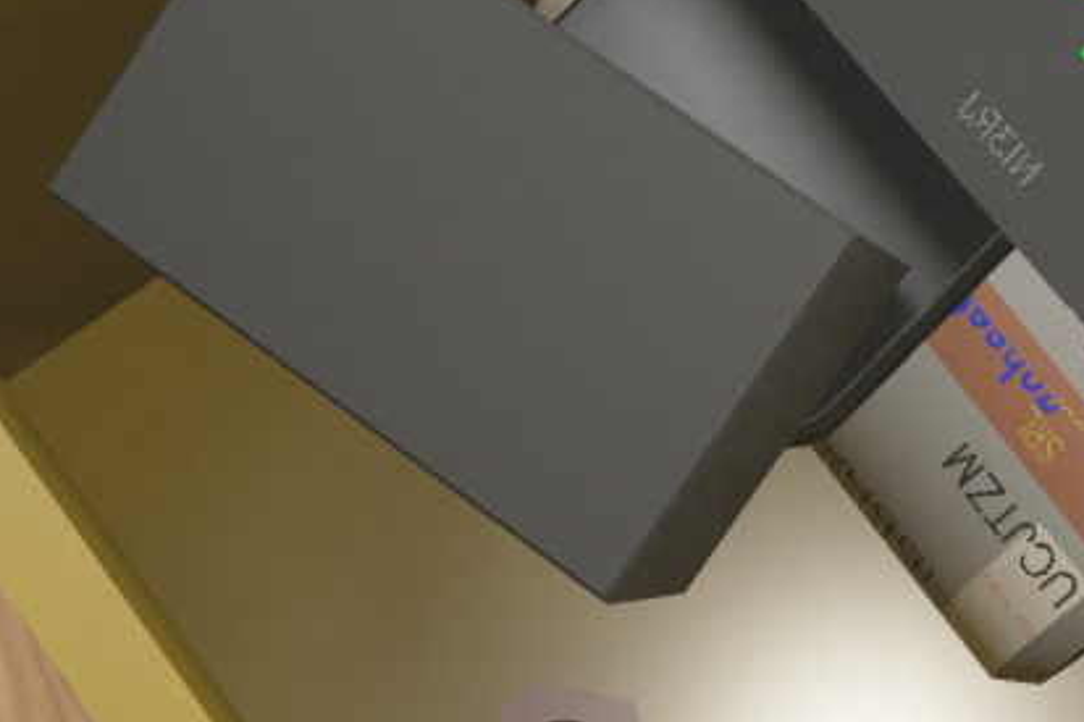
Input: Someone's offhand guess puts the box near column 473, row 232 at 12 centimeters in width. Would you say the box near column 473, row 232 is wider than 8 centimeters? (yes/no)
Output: no
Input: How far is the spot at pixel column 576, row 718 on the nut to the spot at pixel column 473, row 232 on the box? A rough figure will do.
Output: 17 centimeters
